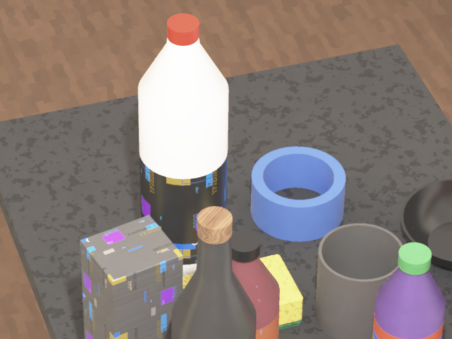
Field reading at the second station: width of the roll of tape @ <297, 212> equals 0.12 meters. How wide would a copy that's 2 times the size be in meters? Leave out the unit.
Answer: 0.24
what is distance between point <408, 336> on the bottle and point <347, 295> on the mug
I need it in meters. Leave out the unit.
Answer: 0.17
